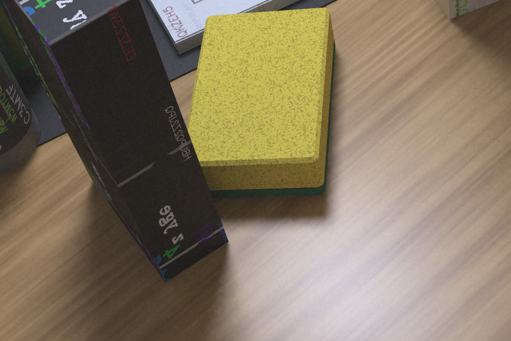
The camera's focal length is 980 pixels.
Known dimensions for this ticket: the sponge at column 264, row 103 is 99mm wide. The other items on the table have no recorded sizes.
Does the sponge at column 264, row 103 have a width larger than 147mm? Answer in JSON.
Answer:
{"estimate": false}
